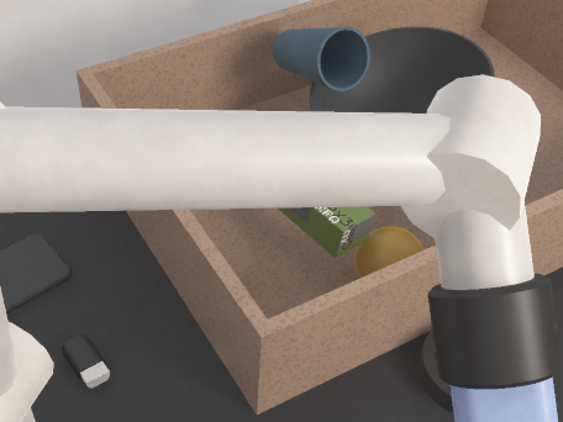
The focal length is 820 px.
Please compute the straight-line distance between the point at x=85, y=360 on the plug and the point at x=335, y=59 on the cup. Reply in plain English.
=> Close to 16.9 inches.
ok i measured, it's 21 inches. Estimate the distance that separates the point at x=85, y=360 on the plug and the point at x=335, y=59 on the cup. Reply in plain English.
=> Straight line: 21 inches.
